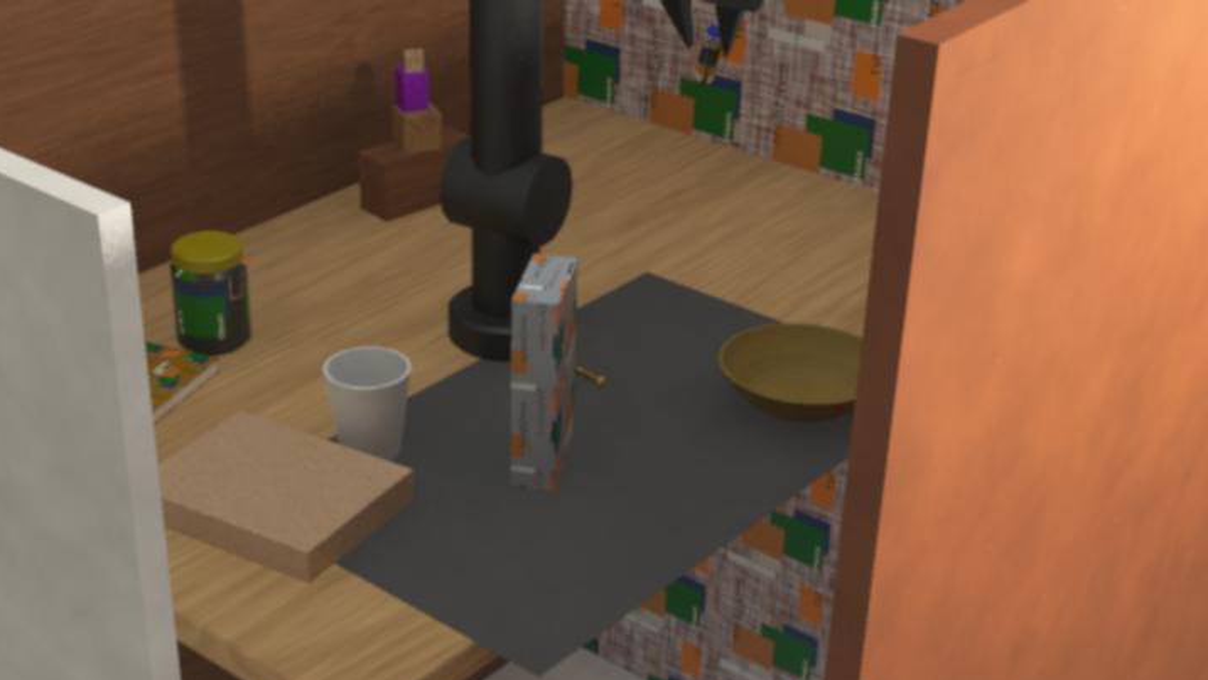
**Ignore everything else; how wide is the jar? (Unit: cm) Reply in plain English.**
The jar measures 7 centimeters across.

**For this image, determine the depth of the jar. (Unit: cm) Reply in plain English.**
In camera coordinates, the jar has a depth of 168 centimeters.

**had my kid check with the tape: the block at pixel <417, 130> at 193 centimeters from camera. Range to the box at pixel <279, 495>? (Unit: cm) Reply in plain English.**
The distance between the lens and the box at pixel <279, 495> is 143 centimeters.

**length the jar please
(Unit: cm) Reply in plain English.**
The true length of the jar, not its pixel size, is 11 centimeters.

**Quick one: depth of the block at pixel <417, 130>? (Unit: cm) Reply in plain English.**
Seen from the camera, the block at pixel <417, 130> lies at a depth of 193 centimeters.

